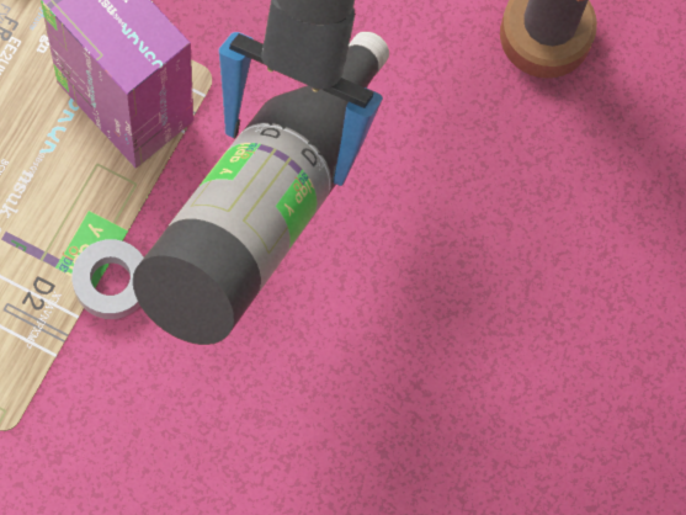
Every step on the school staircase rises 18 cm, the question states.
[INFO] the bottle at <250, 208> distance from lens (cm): 152
